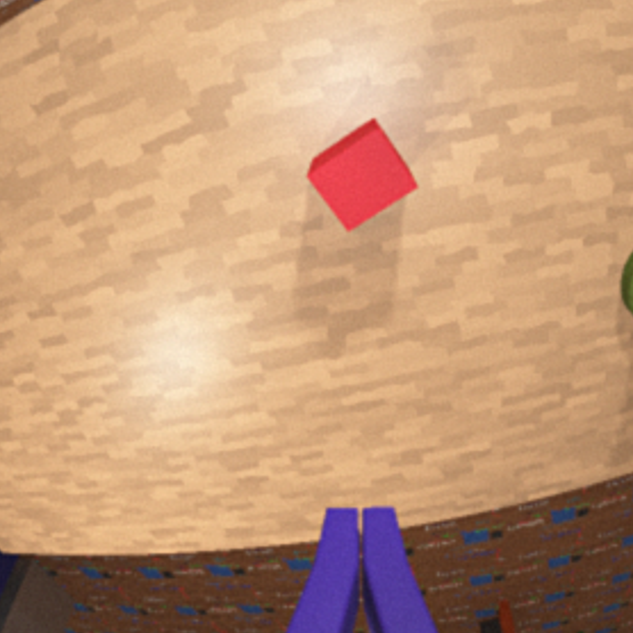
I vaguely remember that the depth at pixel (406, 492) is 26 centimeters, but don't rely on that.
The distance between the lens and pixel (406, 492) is 51.6 centimeters.
